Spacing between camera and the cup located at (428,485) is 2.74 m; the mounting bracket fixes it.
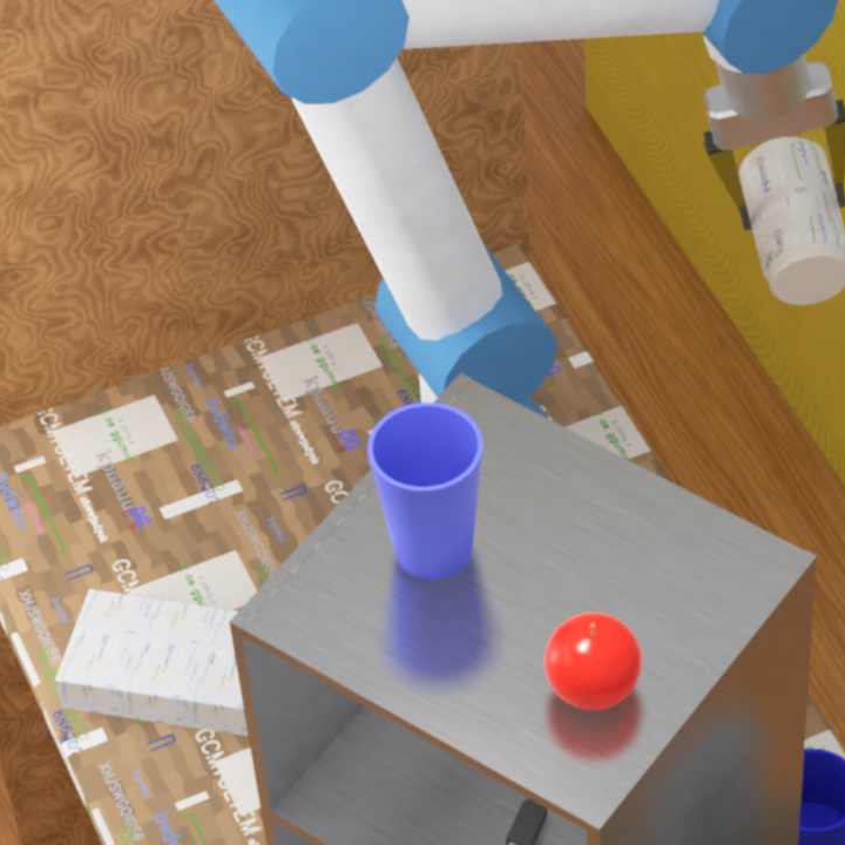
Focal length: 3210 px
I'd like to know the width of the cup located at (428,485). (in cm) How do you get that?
Depth = 274.0 cm (given)
Opposite edges: (381, 503), (479, 477)
Apparent span = √((479 - 381)² + (503 - 477)²) = 101 px
Physical span = depth · apparent span / focal length = 274.0 · 101 / 3210 = 8.6 cm
